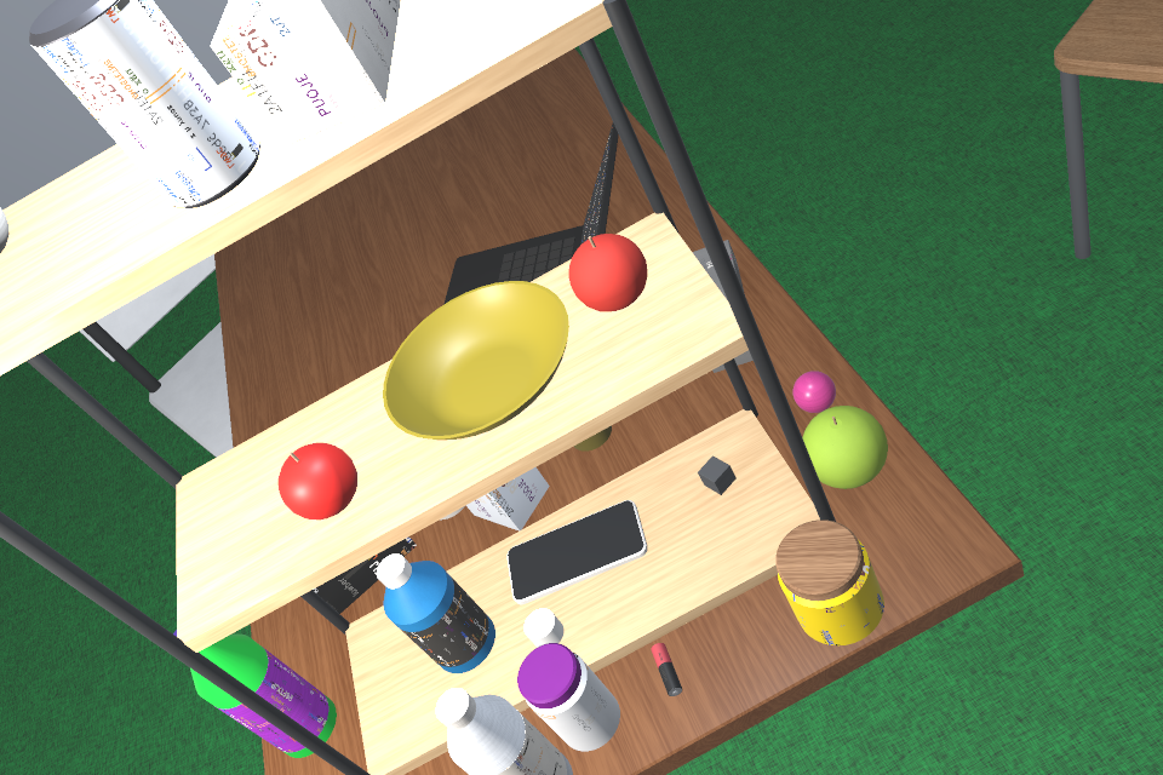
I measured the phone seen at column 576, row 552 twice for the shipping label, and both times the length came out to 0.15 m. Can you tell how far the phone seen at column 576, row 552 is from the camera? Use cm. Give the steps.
Physical span = 15.0 cm (your figure)
Opposite edges: (510, 578), (641, 525)
Apparent span = √((641 − 510)² + (578 − 525)²) = 141 px
Focal length ≈ 1020 px
Depth = focal length × physical span ÷ apparent span = 1020 × 15.0 ÷ 141 = 108.5 cm
